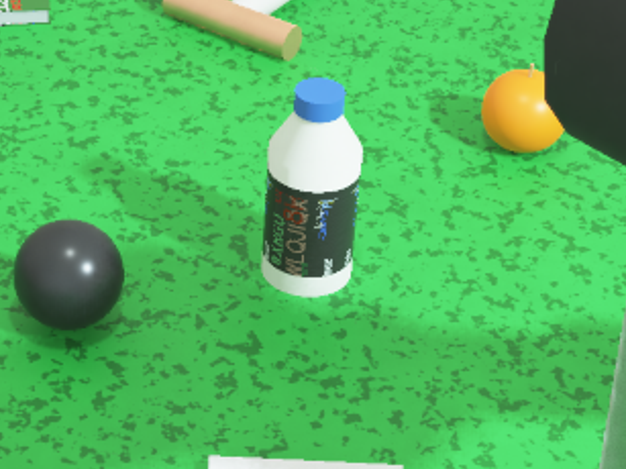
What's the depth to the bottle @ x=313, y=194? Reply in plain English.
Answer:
Roughly 1.172 m.
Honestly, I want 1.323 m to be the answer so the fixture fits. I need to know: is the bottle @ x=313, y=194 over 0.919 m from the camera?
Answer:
Yes
